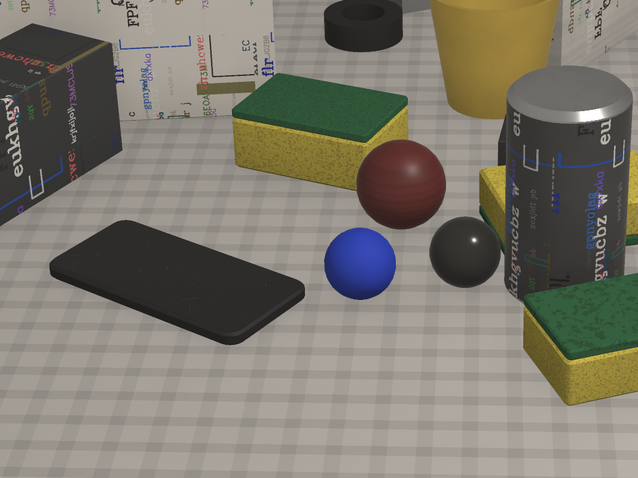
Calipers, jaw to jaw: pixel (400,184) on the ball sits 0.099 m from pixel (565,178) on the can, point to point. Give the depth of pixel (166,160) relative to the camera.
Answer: ~0.902 m
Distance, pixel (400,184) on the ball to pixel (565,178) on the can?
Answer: 0.099 m
